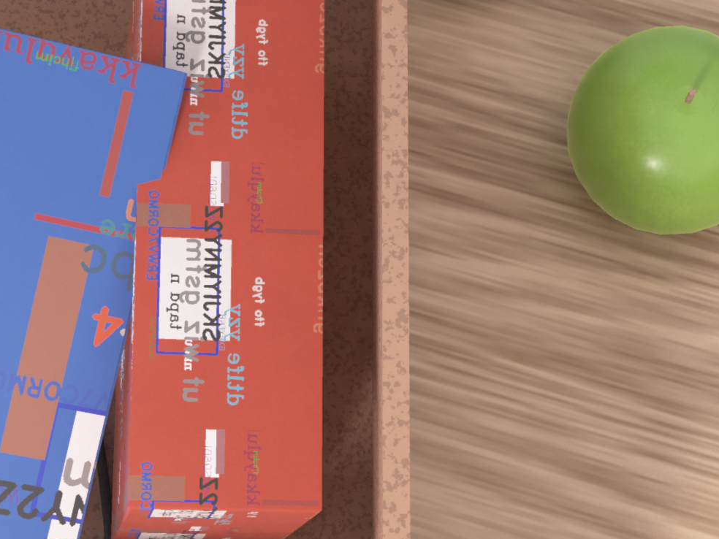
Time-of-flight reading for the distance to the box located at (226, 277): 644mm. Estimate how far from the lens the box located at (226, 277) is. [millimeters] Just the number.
644
